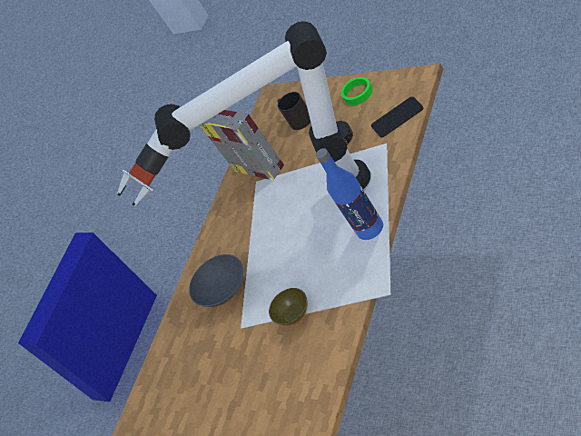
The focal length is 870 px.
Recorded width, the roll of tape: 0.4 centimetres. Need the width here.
0.4 centimetres can't be right. It looks like about 9 centimetres.
